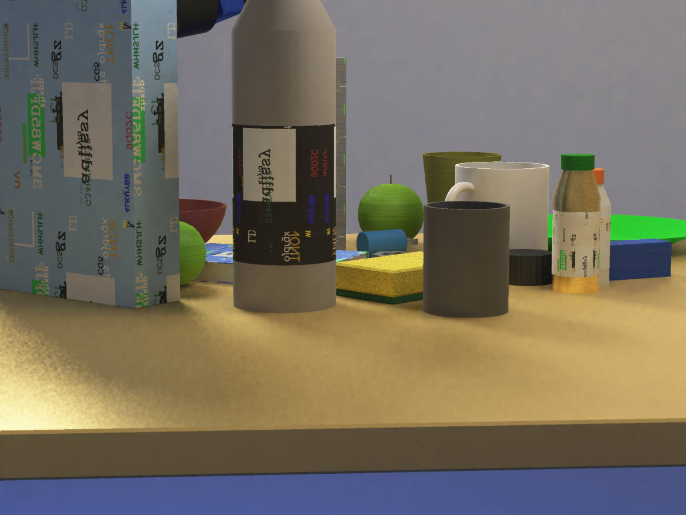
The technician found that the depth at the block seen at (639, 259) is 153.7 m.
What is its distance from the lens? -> About 153.7 centimeters, going by the photo. Is 153.7 m a typo?
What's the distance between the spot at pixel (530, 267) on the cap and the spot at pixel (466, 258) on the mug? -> ~18.8 centimeters
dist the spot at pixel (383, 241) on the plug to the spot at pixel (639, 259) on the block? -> ~27.9 centimeters
